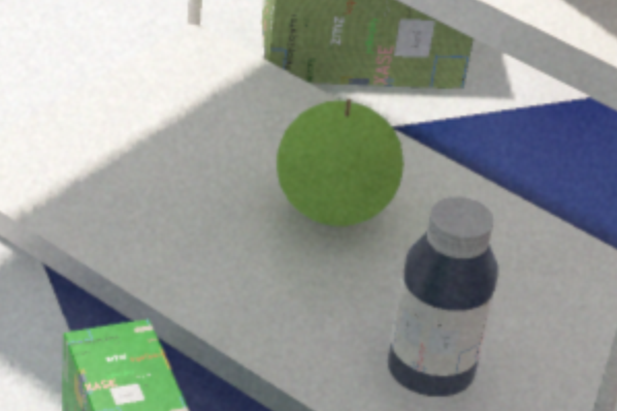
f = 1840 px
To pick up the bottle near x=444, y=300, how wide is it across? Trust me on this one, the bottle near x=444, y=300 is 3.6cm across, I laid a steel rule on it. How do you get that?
True size ≈ 3.6 cm (from the question)
No estimate is needed, so the answer is 3.6 cm.
